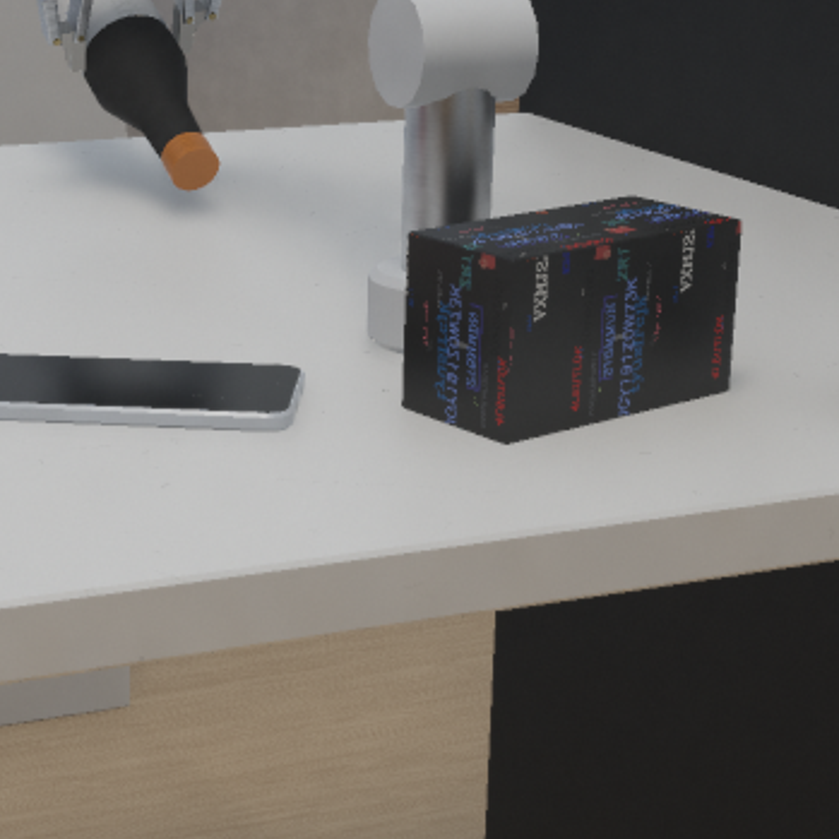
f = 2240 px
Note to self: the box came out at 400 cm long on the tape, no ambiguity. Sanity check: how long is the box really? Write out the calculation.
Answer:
400 cm can't be right, so I'll go by the picture.
Depth ≈ 93.8 cm
Edges: (405, 346), (735, 293)
Span in the image = √((735 - 405)² + (346 - 293)²) = 334 px
Physical span = depth × span in the image / focal length = 93.8 × 334 / 2240 = 14.0 cm
